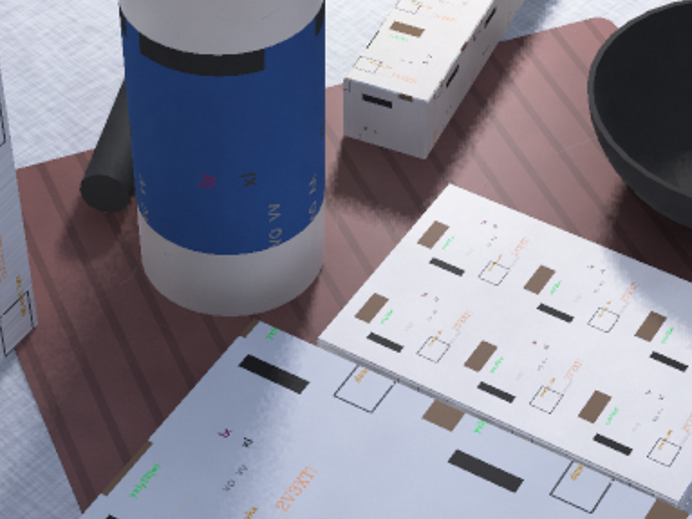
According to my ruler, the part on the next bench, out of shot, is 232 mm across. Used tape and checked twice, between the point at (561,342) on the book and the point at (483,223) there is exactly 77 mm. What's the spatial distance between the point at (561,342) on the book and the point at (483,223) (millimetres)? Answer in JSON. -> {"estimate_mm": 77}
